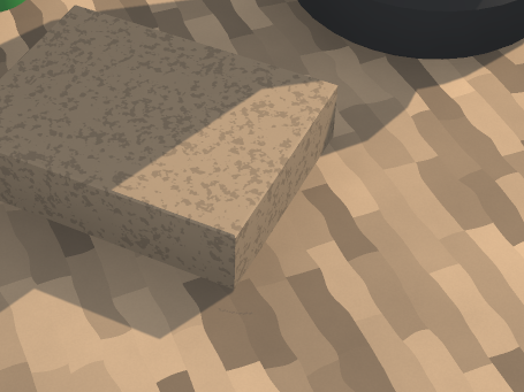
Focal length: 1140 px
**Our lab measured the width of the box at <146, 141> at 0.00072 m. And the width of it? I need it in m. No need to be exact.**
Roughly 0.14 m. The 0.00072 m figure must have the wrong number or unit.

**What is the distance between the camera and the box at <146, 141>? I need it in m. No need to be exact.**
Around 0.46 m

